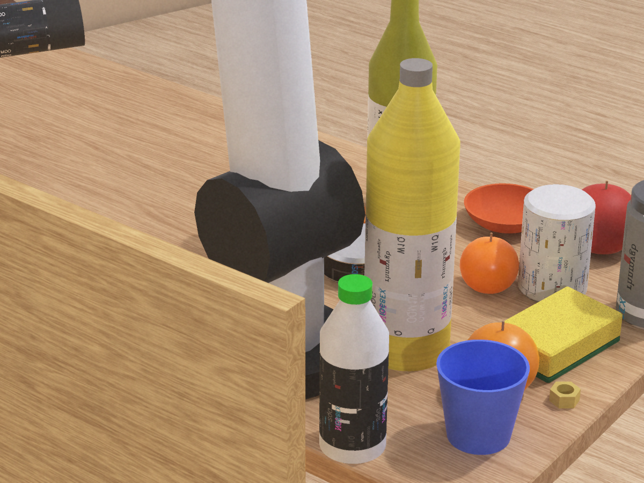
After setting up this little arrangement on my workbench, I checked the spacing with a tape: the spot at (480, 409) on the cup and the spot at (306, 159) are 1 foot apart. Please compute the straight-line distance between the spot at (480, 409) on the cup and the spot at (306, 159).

It comes to 1 foot.

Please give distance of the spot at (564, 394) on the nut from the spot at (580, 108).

8.3 feet

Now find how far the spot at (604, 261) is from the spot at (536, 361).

1 foot

